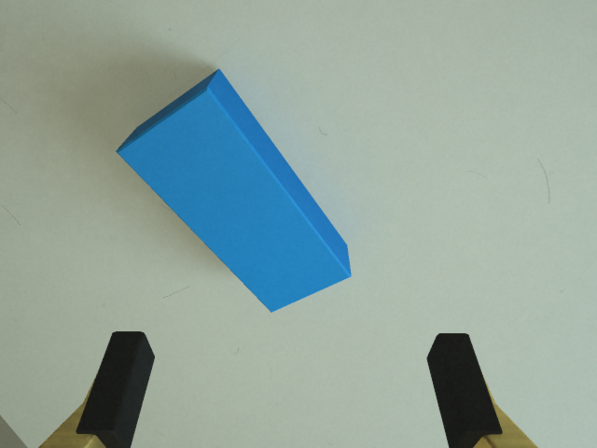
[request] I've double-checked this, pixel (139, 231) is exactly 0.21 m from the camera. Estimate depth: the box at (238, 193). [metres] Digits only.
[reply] 0.17
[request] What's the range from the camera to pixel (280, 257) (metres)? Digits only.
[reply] 0.19
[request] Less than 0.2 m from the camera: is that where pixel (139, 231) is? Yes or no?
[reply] no
